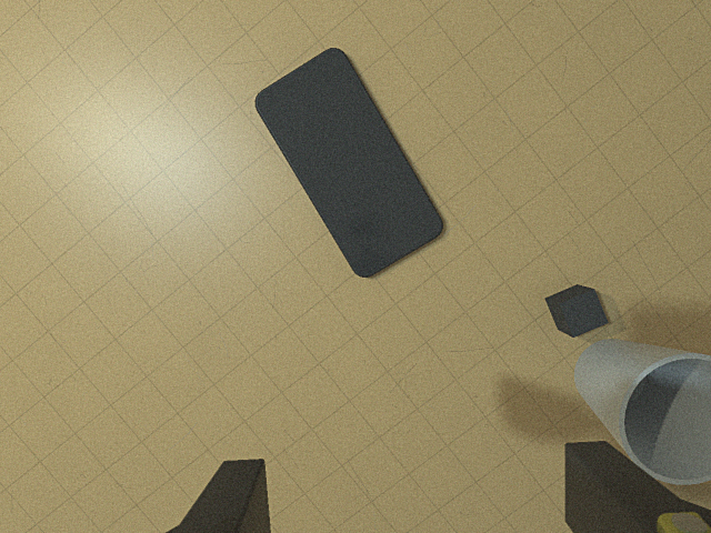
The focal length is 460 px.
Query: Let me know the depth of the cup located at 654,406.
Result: 0.312 m
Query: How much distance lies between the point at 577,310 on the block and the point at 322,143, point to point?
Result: 0.203 m
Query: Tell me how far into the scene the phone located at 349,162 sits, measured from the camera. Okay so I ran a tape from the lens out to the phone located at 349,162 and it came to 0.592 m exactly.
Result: 0.592 m
